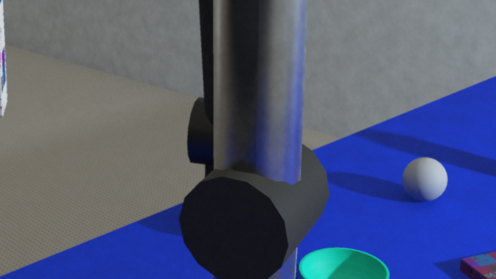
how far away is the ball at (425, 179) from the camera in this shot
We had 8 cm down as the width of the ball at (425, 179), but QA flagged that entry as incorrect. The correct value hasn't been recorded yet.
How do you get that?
True size ≈ 6.3 cm
Edge pixels: (402, 179), (447, 179)
Apparent size = 447 - 402 = 45 px
Focal length ≈ 870 px
Distance from the camera = focal length · true size / apparent size = 870 · 6.3 / 45 = 121.8 cm
